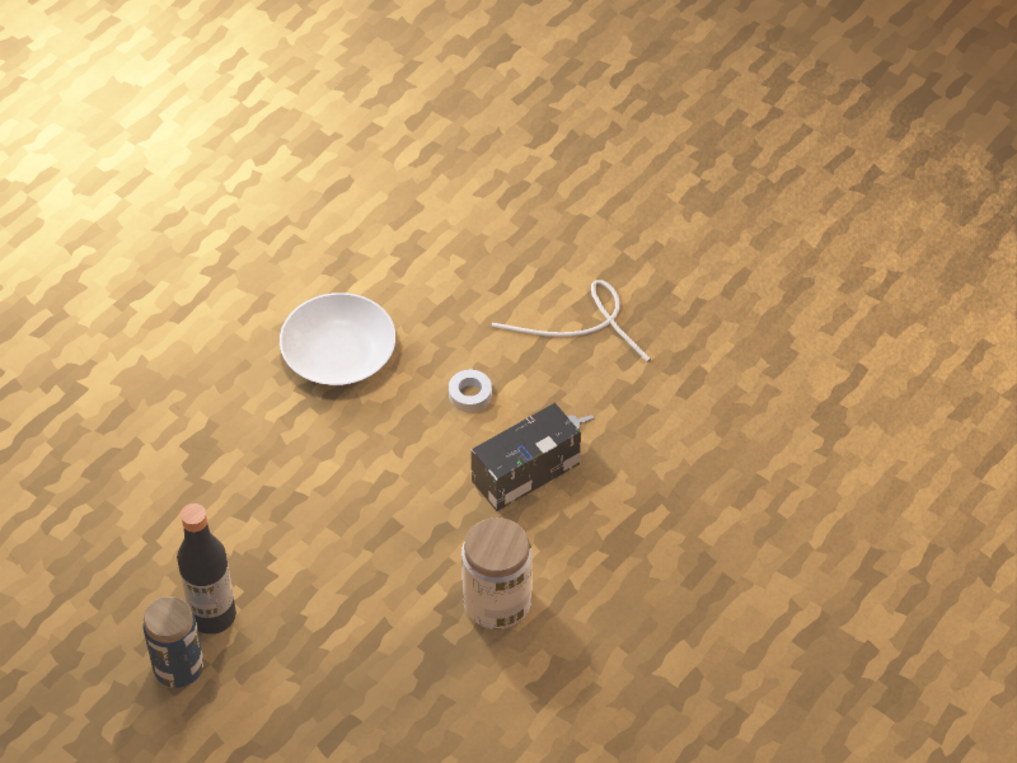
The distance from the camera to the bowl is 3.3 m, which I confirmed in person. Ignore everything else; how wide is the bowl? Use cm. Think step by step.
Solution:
Distance from the camera = 330.0 cm (from the question)
Endpoints: (280, 338), (394, 338)
Span in the image = 394 − 280 = 114 px
Focal length ≈ 2390 px
True span = distance from the camera × span in the image ÷ focal length = 330.0 × 114 ÷ 2390 = 15.7 cm
